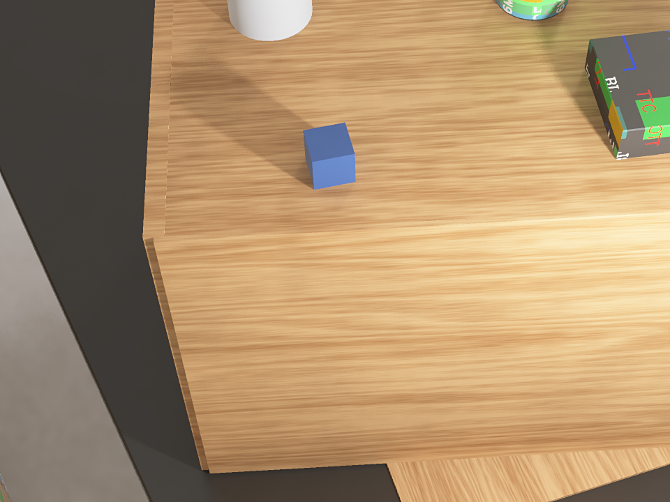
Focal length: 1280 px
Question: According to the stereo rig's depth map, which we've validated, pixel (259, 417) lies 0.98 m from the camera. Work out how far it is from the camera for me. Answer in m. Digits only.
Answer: 0.98

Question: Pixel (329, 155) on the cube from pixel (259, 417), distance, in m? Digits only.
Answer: 0.268

